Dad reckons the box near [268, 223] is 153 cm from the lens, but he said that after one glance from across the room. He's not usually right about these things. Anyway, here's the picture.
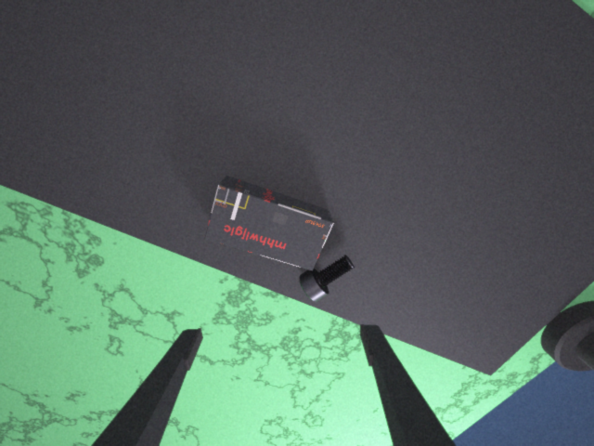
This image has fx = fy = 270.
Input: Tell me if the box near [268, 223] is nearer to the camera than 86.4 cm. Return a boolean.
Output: True
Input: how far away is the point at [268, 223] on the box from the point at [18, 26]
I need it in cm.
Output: 22.6 cm.
